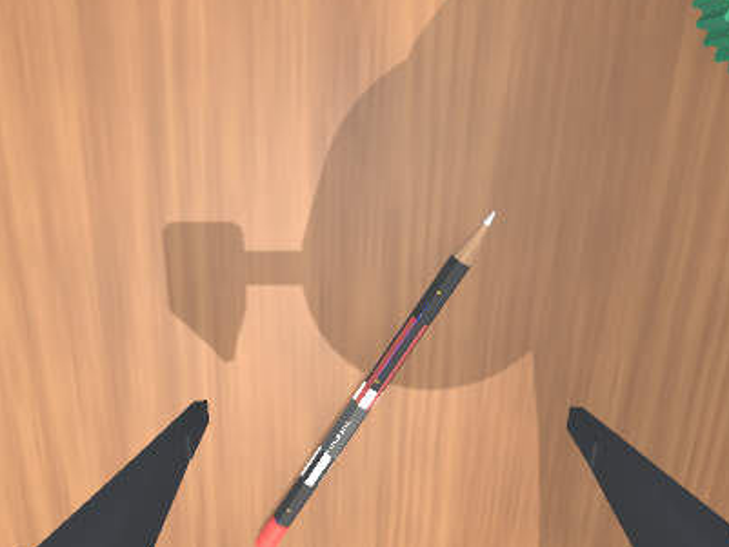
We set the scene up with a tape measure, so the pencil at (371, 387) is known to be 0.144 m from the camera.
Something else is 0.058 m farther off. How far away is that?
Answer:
0.202 m
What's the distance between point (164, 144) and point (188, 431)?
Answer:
0.071 m
